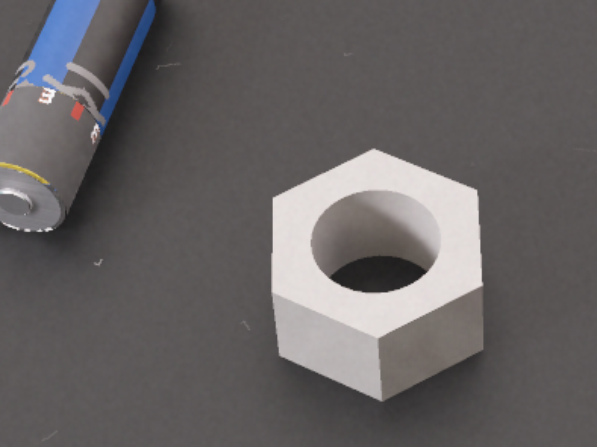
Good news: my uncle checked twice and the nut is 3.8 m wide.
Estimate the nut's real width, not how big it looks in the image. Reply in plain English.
I think there's been a mix-up: it looks like 3.8 centimeters, not 3.8 m.
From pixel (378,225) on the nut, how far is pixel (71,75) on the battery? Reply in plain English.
Roughly 6.9 centimeters.
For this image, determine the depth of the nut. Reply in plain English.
I'd estimate 50.1 centimeters.
